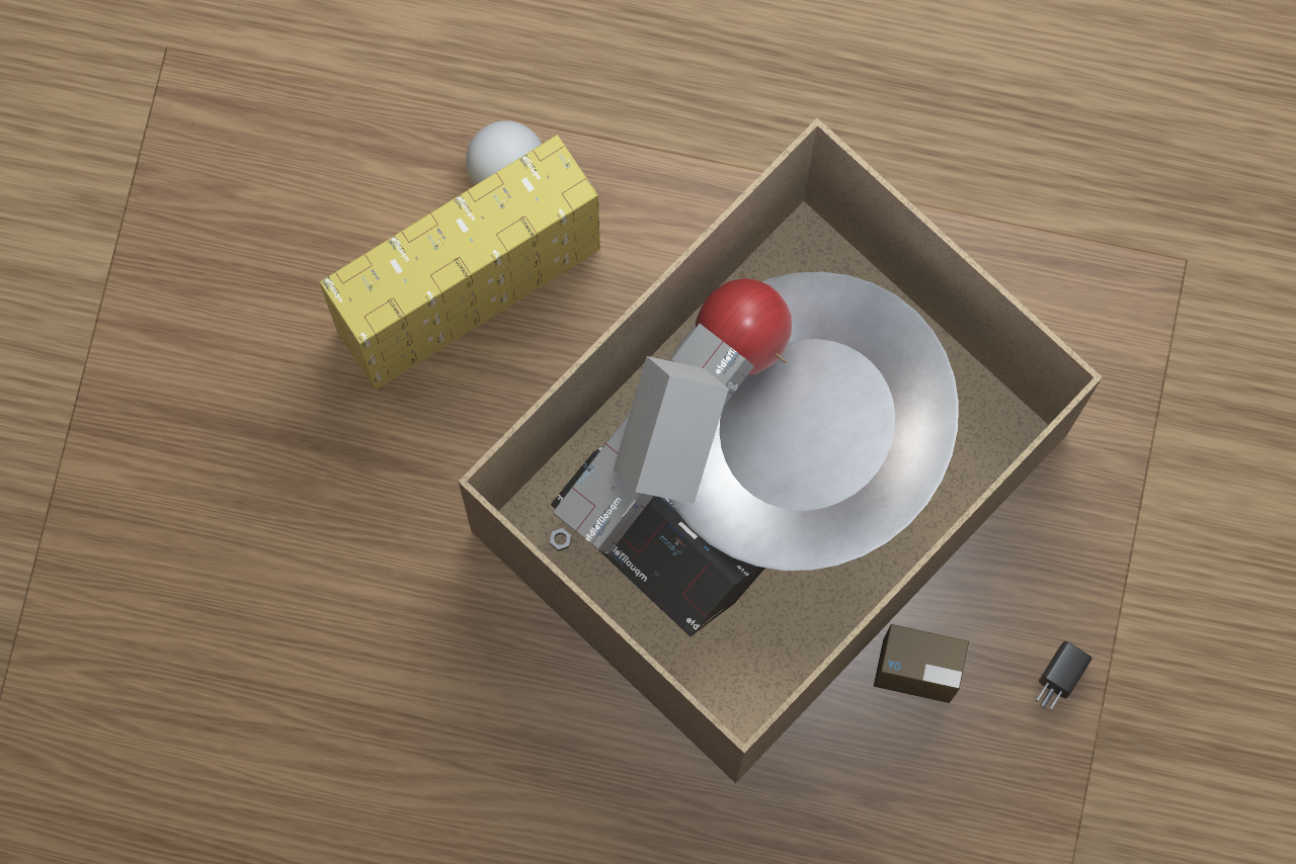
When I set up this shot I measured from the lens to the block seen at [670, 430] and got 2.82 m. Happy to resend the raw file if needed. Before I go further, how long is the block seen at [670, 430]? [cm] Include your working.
Distance from the camera = 282.0 cm (given)
Endpoints: (651, 495), (689, 365)
Size in the image = √((689 − 651)² + (495 − 365)²) = 135 px
Focal length ≈ 3400 px
True size = distance from the camera × size in the image / focal length = 282.0 × 135 / 3400 = 11.2 cm
